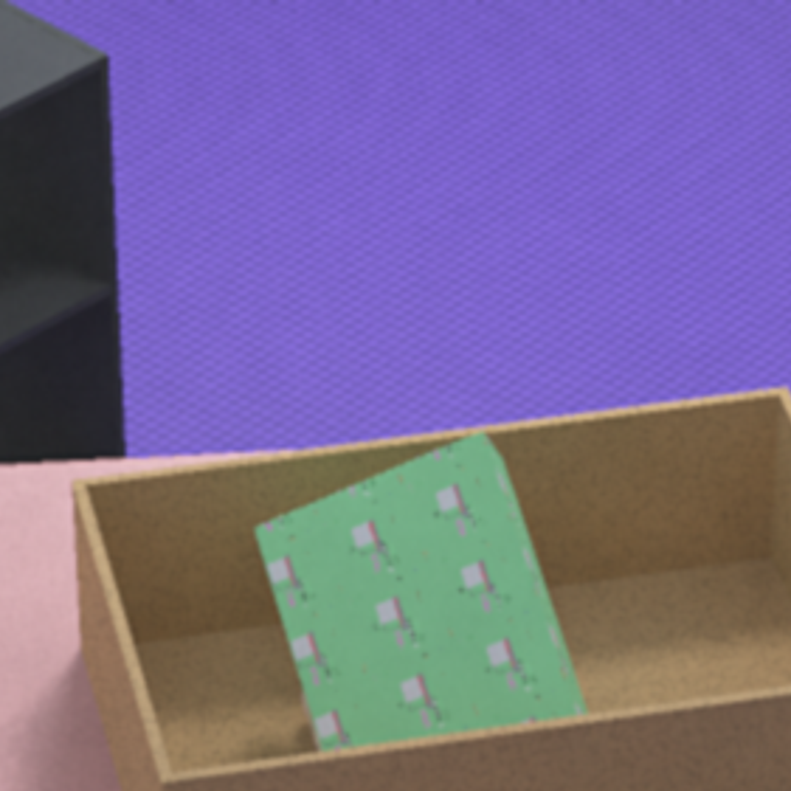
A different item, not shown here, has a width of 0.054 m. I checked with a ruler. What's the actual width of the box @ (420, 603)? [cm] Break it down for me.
Depth ≈ 402.8 cm
Edge pixels: (293, 652), (539, 570)
Size in pixels = √((539 - 293)² + (652 - 570)²) = 259 px
Focal length ≈ 5140 px
Physical size = depth × size in pixels / focal length = 402.8 × 259 / 5140 = 20.3 cm
